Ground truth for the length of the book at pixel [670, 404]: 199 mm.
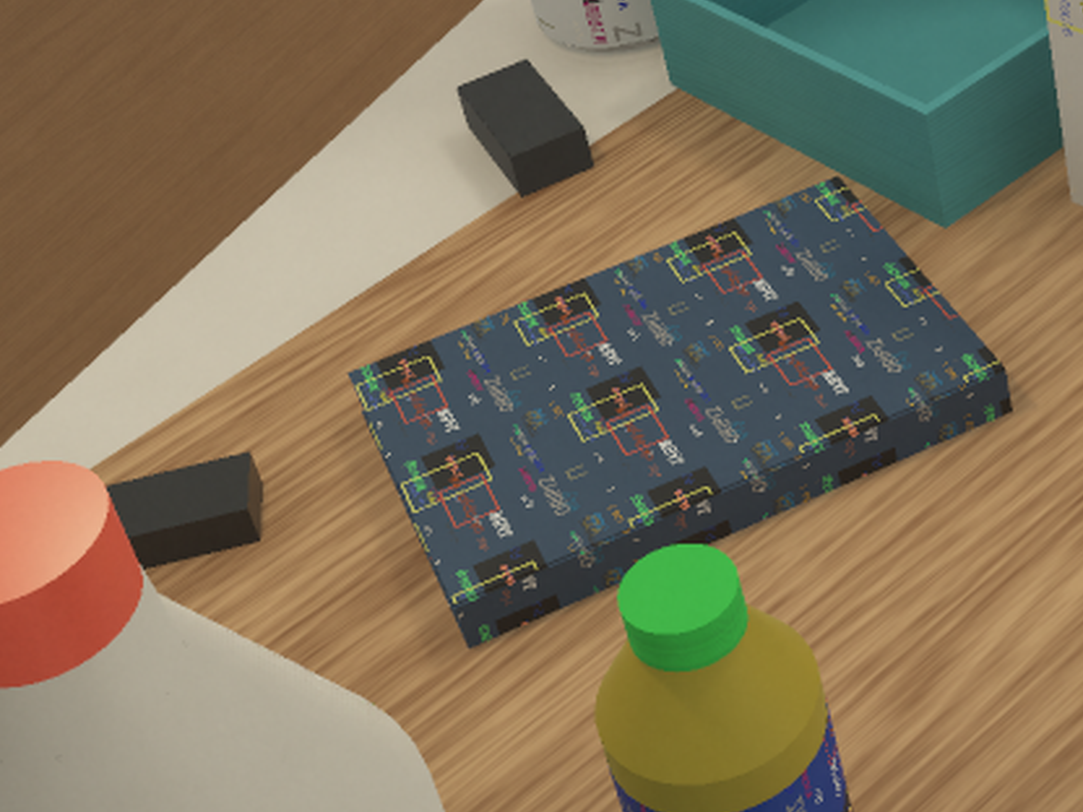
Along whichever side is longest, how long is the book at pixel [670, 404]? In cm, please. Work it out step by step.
Actual size = 19.9 cm (given)
Answer: 19.9 cm
